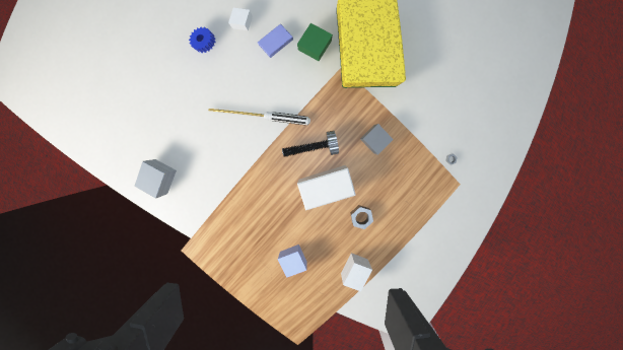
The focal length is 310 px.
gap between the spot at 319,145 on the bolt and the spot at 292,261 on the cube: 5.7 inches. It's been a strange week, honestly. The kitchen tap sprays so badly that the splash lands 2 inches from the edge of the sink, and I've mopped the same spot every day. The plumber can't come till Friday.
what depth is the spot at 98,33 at 14.6 inches
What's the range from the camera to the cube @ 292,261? 14.8 inches
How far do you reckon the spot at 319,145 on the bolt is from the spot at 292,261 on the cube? 5.7 inches
